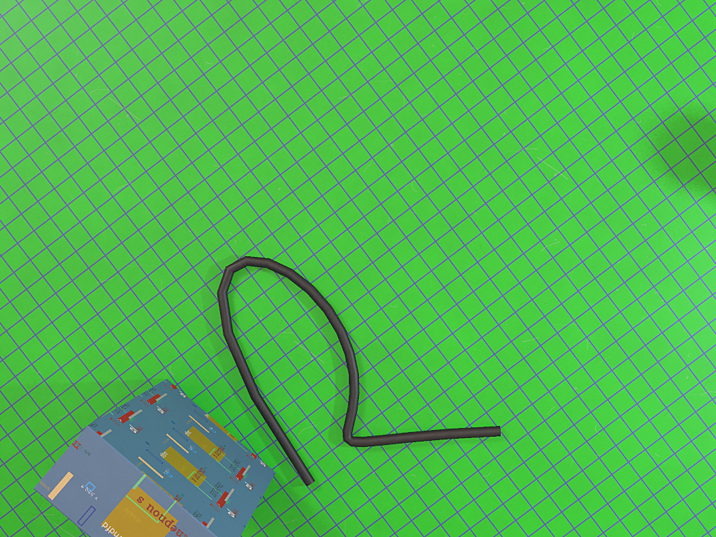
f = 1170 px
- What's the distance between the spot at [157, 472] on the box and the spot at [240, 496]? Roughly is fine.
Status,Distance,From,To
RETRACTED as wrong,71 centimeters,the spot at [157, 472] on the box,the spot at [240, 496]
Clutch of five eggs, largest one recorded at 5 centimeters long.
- ~8 centimeters
